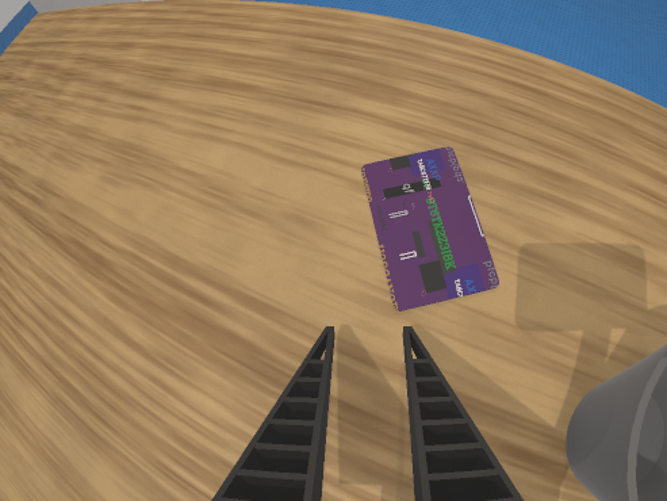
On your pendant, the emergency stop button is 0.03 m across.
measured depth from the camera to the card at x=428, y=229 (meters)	0.2
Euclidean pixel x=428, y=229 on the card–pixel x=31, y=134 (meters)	0.38
